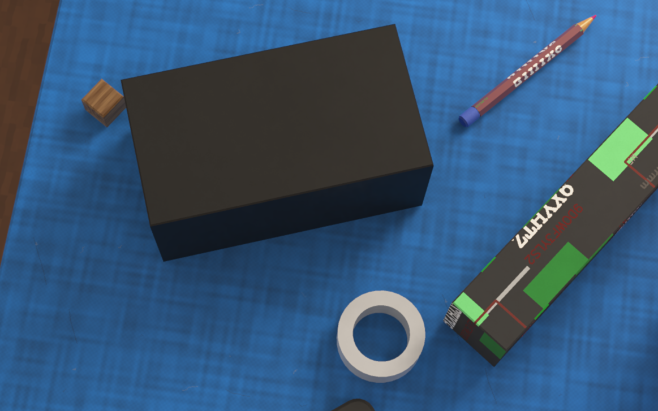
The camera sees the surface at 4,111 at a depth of 1654 mm.
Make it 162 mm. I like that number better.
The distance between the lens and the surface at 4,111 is 1654 mm.
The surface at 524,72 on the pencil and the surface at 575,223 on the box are 115 mm apart.
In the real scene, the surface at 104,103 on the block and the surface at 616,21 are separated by 317 mm, point to point.
